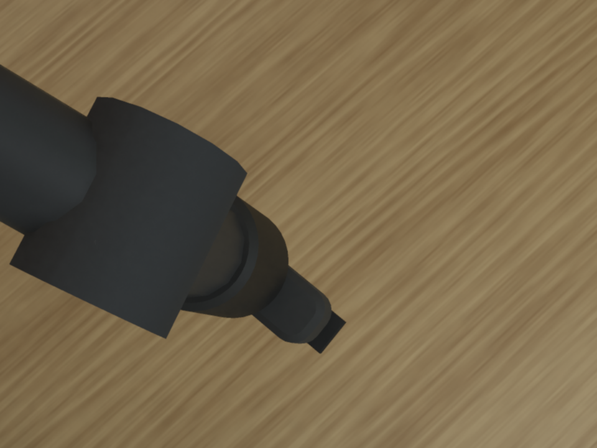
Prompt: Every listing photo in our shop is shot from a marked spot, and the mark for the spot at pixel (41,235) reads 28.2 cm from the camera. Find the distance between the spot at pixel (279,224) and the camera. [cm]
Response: The depth is 68 cm.

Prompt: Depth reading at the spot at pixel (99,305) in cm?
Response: It's 27.5 cm away.

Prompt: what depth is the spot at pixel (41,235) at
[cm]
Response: From what you told me, 28.2 cm.

